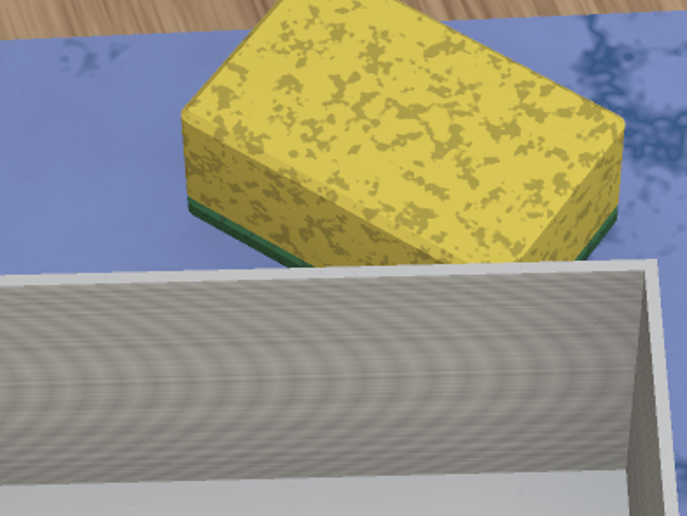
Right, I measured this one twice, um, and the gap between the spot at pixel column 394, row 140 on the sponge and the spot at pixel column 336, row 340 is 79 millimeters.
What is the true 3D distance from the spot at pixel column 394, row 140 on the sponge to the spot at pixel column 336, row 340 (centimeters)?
7.9

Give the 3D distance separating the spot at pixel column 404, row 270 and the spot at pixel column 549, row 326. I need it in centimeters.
4.1

